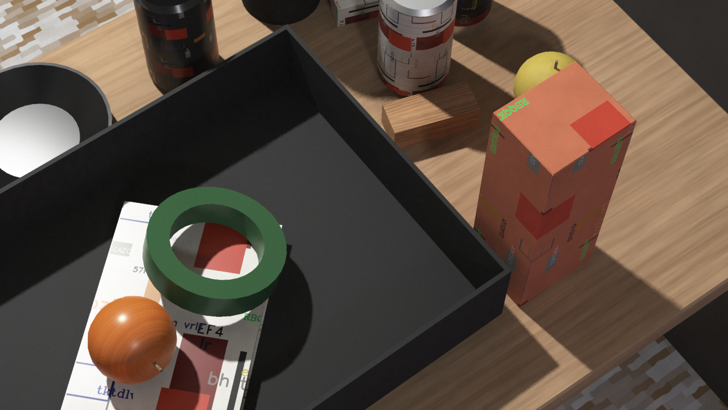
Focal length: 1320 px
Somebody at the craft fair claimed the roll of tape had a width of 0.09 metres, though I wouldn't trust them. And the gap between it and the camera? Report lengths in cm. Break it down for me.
Real span ≈ 11.0 cm
Opposite edges: (145, 234), (282, 269)
Span in the image = √((282 − 145)² + (269 − 234)²) = 141 px
Distance from the camera = focal length × real span ÷ span in the image = 1320 × 11.0 ÷ 141 = 103.0 cm
